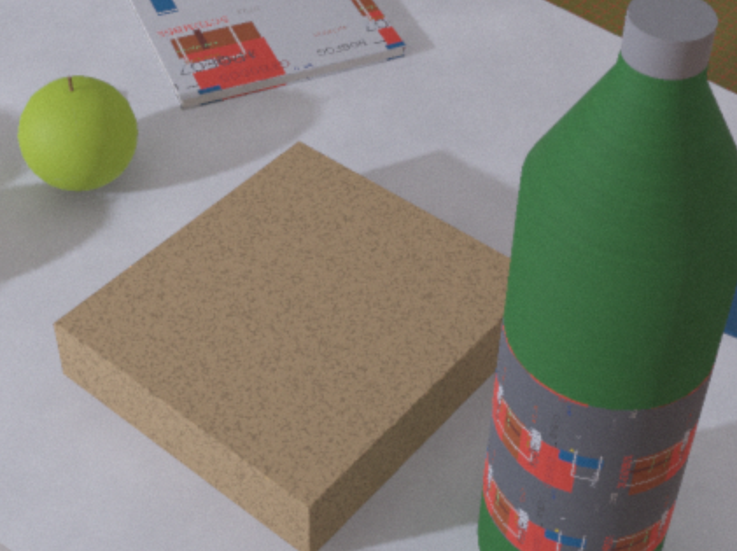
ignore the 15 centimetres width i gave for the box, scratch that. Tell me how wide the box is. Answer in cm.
Roughly 19.9 cm
